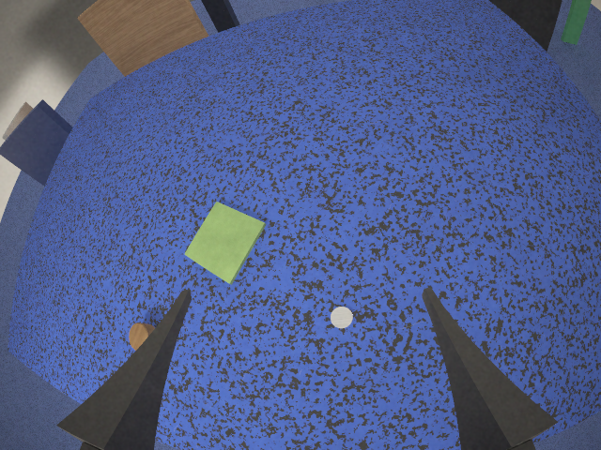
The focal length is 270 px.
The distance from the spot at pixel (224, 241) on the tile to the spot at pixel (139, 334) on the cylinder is 16.5 cm.
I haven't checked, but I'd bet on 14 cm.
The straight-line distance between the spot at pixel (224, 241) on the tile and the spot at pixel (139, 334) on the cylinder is 16.5 cm.
